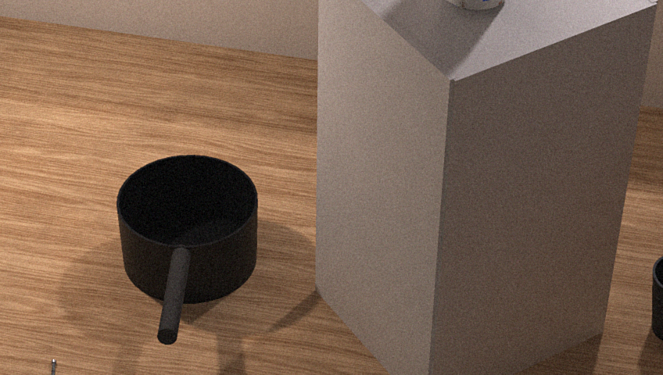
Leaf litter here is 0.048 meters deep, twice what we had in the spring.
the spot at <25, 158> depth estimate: 2.3 meters
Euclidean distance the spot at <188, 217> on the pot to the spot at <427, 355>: 0.44 meters
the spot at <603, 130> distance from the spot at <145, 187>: 0.61 meters
